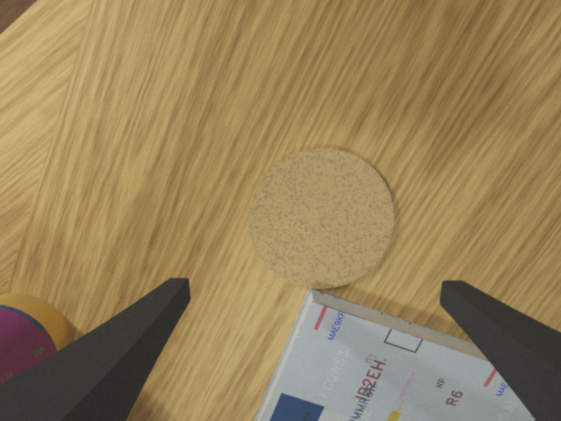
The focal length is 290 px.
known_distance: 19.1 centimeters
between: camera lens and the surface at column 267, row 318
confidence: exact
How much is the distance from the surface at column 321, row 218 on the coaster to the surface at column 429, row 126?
7.9 centimeters
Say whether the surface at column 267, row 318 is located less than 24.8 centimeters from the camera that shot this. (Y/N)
Y
